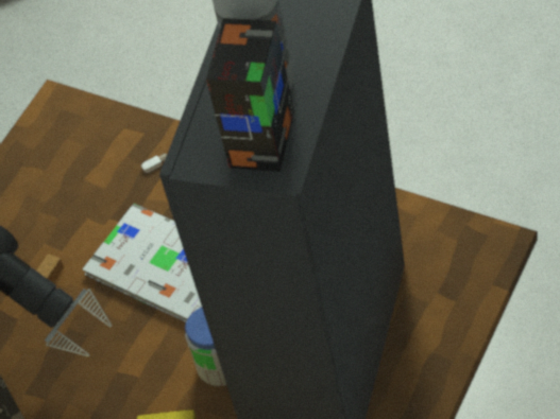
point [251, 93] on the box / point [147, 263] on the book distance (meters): 0.92
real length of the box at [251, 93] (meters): 0.19
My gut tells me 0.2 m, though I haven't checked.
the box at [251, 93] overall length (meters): 0.19
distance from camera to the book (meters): 2.6
